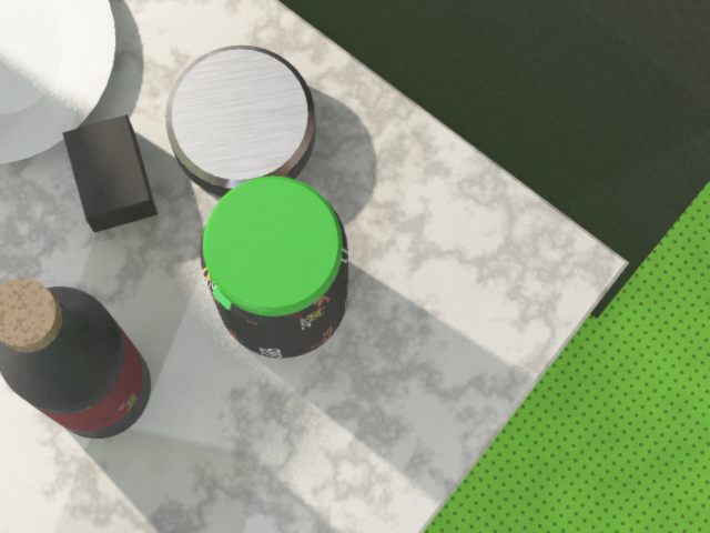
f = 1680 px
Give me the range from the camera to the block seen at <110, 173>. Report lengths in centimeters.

It's about 94.7 cm away.

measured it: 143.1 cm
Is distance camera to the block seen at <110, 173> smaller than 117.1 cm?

No.

